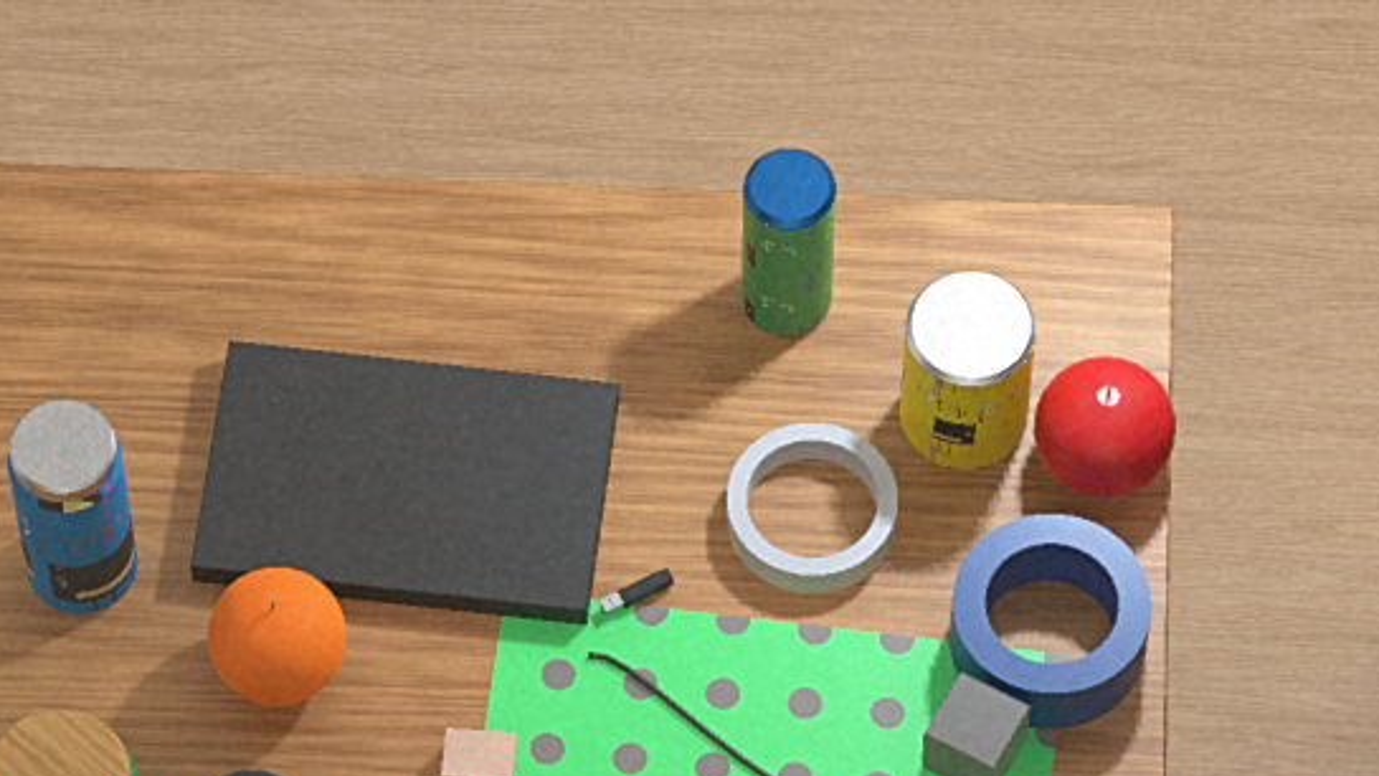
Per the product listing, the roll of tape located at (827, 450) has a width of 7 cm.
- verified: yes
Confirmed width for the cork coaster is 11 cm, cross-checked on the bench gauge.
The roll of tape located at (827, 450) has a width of 7 cm.
